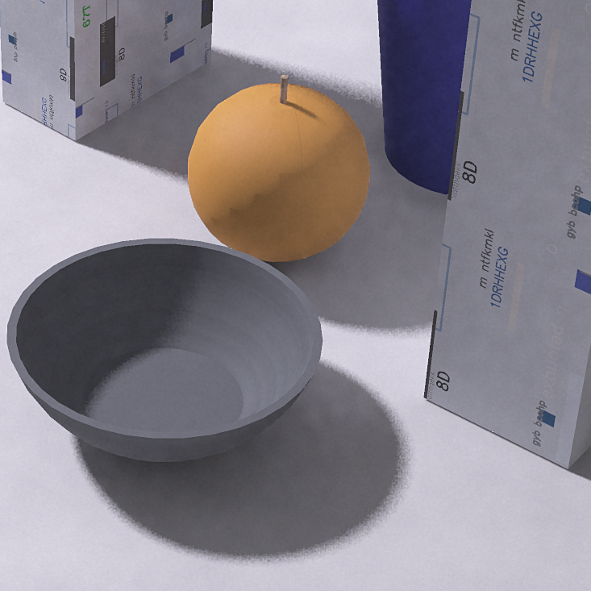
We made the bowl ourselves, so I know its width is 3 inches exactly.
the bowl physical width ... 3 inches
